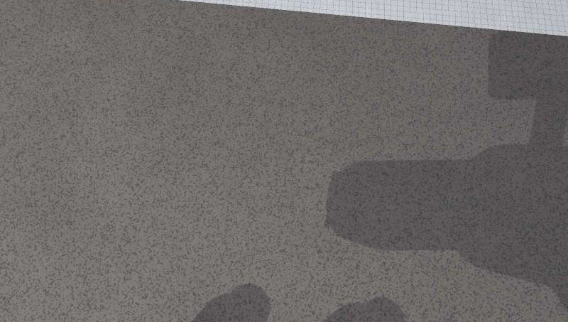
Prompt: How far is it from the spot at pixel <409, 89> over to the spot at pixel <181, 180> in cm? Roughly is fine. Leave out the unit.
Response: 22

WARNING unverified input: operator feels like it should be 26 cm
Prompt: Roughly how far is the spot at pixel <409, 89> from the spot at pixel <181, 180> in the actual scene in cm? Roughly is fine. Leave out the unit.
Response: 22

